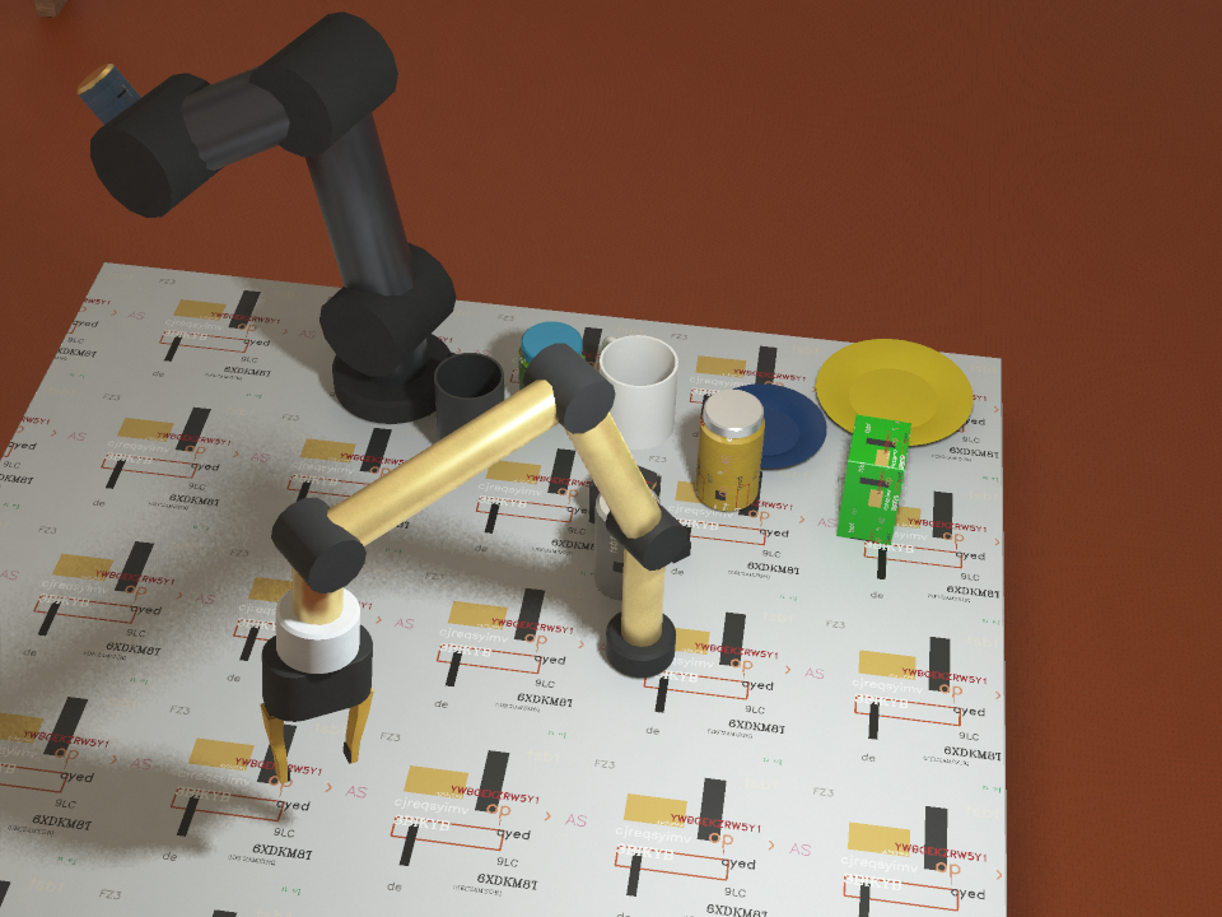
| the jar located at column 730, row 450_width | 0.07 m |
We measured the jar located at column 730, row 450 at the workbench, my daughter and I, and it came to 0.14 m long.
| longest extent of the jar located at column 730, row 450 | 0.14 m |
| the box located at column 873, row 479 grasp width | 0.06 m |
